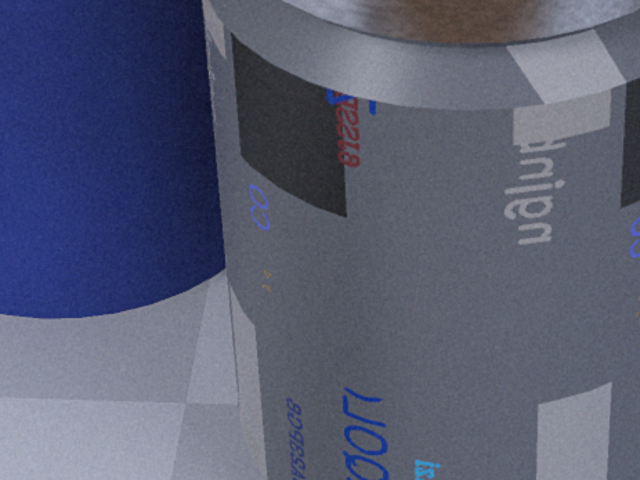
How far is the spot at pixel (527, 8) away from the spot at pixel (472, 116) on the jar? It comes to 14 millimeters.
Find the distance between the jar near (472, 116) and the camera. It's roughly 254 millimeters from the lens.
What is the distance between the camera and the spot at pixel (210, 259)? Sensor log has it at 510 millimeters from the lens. I'll go with the given 510 millimeters.
